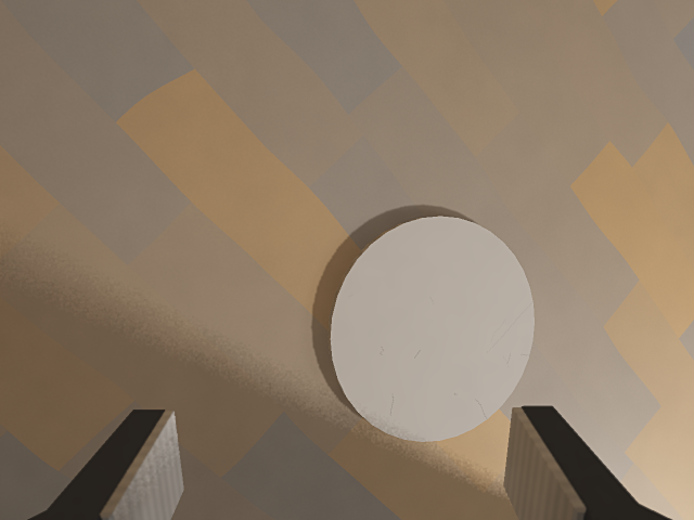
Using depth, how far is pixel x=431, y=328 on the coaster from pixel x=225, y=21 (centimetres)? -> 13.8 cm.
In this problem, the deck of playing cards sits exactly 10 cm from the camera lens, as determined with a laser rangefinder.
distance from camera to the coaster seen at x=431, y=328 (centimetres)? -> 18.5 cm.
